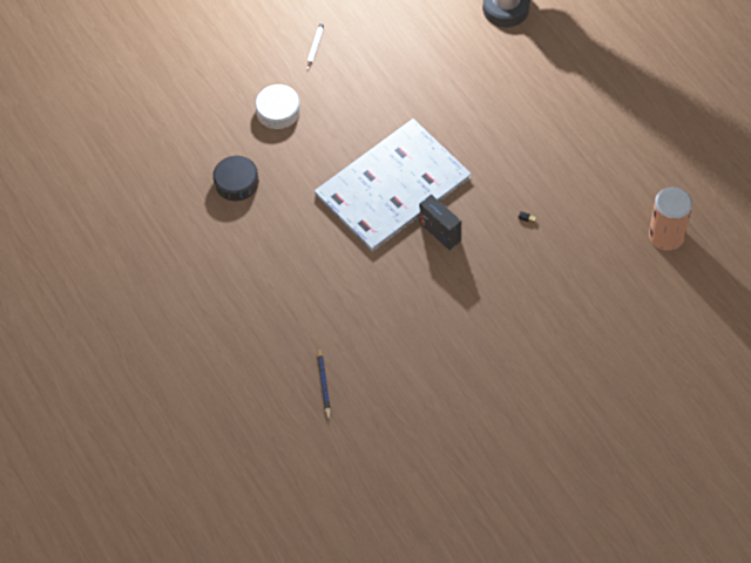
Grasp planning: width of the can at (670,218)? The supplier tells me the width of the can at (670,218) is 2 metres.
Roughly 0.06 metres. The 2 metres figure must have the wrong number or unit.

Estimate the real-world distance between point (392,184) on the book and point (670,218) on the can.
About 0.53 metres, straight-line.

